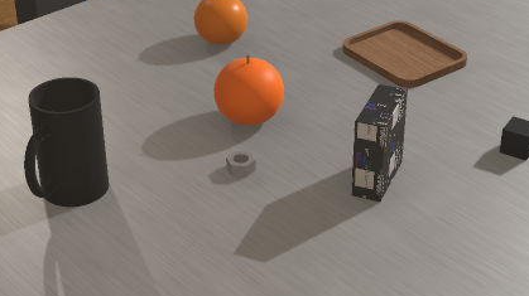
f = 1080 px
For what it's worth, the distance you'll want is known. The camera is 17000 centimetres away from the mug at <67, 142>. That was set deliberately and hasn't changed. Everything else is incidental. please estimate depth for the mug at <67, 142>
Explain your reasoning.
17000 centimetres can't be right, so I'll go by the picture.
Physical size ≈ 12.3 cm
Edge pixels: (56, 78), (69, 206)
Size in pixels = sqrt((69 - 56)^2 + (206 - 78)^2) = 129 px
Distance from the camera = focal length * physical size / size in pixels = 1080 * 12.3 / 129 = 103.0 cm
